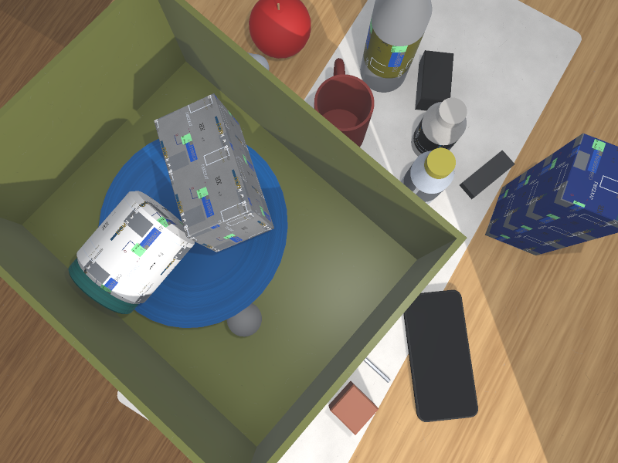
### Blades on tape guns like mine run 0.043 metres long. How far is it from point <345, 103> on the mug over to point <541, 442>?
From point <345, 103> on the mug to point <541, 442> it is 0.461 metres.

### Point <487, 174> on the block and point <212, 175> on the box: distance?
The distance from point <487, 174> on the block to point <212, 175> on the box is 0.338 metres.

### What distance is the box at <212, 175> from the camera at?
The range from the camera to the box at <212, 175> is 0.515 metres.

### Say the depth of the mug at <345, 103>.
The camera depth at the mug at <345, 103> is 0.641 metres.

